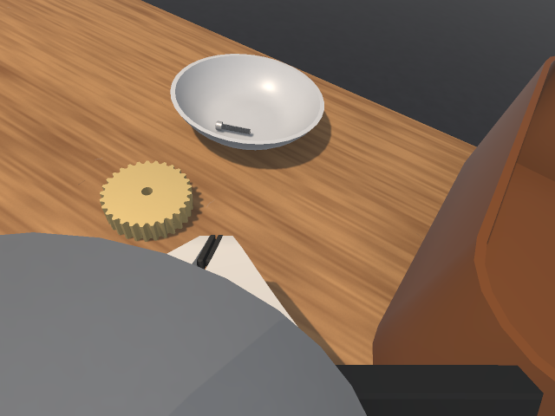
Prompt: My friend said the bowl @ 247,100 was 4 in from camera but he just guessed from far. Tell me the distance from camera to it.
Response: Measured from the camera, the bowl @ 247,100 is 10 in away.

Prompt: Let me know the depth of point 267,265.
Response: Relative to the camera, point 267,265 sits at a depth of 7 in.

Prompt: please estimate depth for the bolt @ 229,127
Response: Seen from the camera, the bolt @ 229,127 lies at a depth of 9 in.

